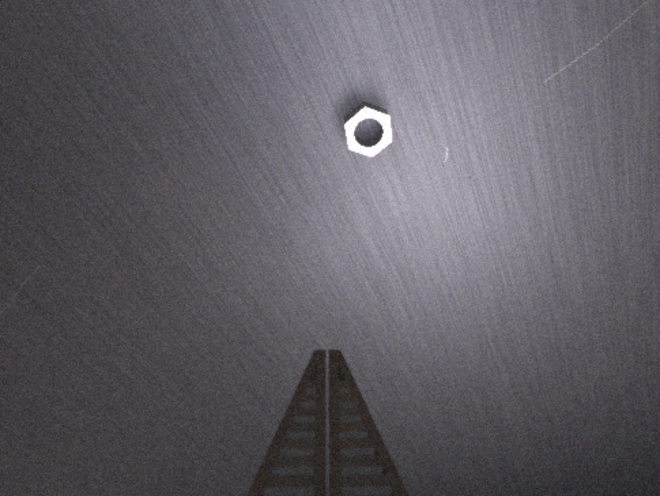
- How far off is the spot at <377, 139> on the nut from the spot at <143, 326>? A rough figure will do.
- approx. 18 cm
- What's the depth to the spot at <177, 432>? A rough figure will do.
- approx. 31 cm
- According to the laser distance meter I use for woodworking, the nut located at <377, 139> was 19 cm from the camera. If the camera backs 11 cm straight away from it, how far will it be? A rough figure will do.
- 30 cm
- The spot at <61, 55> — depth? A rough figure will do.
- approx. 18 cm
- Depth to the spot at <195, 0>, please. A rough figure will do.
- approx. 16 cm
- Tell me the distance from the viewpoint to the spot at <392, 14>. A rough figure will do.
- approx. 17 cm
